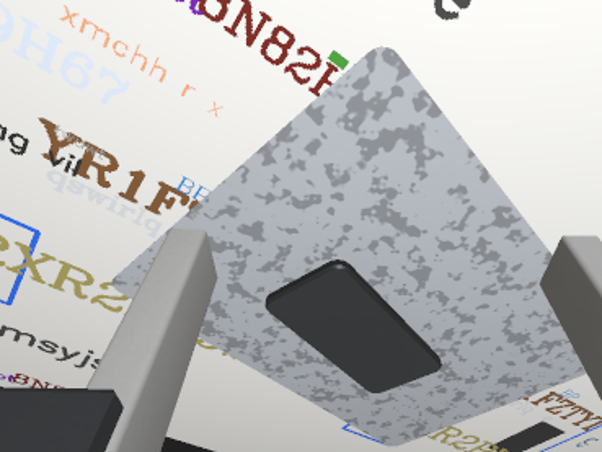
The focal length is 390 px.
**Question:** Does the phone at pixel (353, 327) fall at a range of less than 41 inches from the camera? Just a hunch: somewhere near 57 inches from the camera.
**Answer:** yes

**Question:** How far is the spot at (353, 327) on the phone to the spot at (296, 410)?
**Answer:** 5.6 inches

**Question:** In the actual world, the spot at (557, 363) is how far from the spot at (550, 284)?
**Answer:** 11.9 inches

